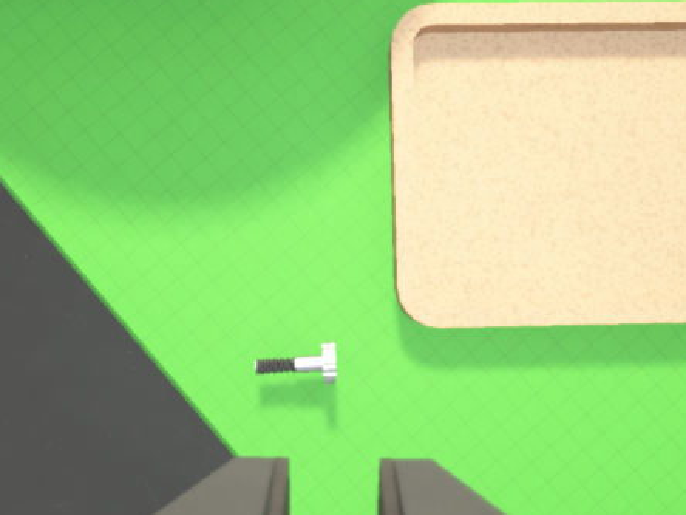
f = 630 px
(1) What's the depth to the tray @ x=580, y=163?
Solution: 23.4 cm from the camera.
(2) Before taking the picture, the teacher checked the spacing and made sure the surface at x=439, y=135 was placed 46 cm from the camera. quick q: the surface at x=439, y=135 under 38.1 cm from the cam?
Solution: No
